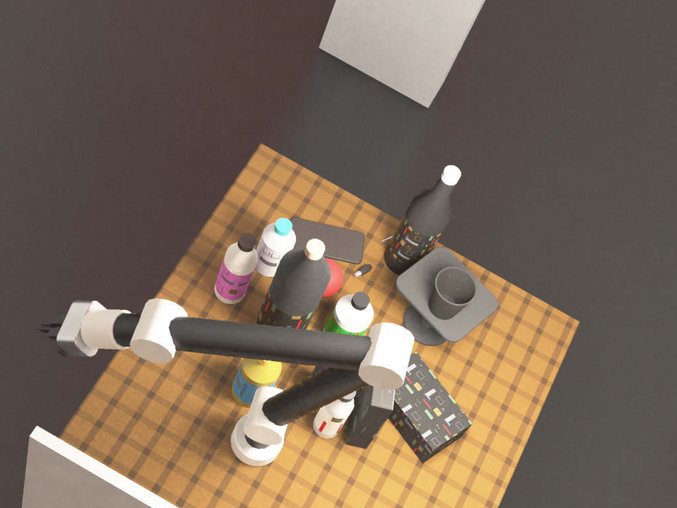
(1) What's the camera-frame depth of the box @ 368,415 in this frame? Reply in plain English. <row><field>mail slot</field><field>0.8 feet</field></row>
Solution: That's 7 feet.
